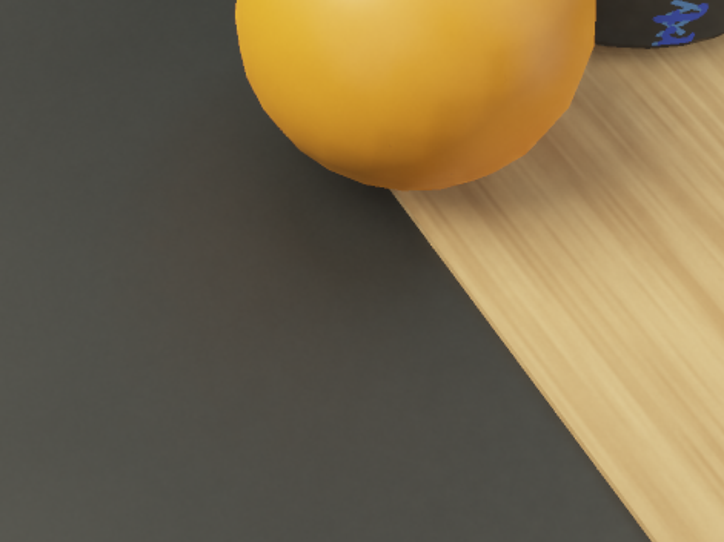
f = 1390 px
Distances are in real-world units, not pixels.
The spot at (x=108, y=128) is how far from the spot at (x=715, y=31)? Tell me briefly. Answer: Looks like 121 millimetres.
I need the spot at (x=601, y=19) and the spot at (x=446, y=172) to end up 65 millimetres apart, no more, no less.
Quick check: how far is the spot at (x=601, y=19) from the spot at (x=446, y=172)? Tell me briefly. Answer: roughly 62 millimetres
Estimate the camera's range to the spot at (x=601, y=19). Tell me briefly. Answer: It's roughly 268 millimetres from the lens.
